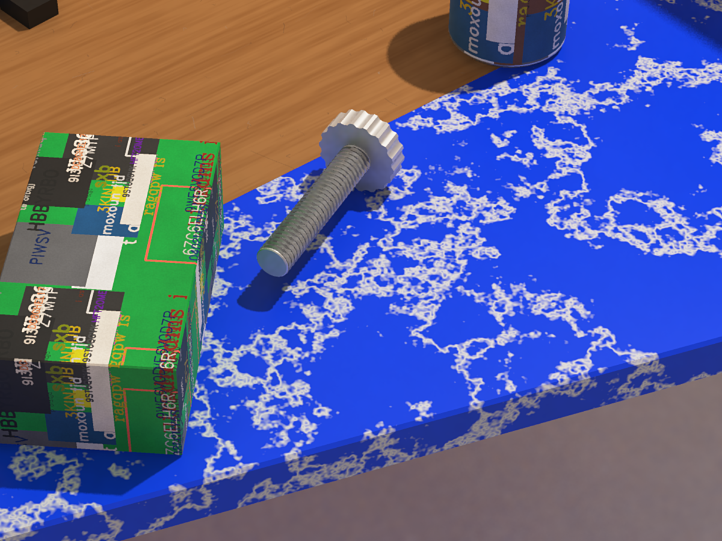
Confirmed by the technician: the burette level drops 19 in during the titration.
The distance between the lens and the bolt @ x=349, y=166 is 43.4 in.
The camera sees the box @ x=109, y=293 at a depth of 38.6 in.
